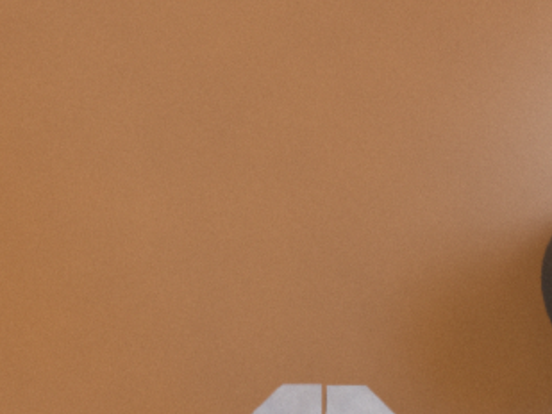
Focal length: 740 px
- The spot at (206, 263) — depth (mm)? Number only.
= 221
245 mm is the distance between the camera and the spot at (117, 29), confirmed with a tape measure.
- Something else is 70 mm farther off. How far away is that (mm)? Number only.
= 315
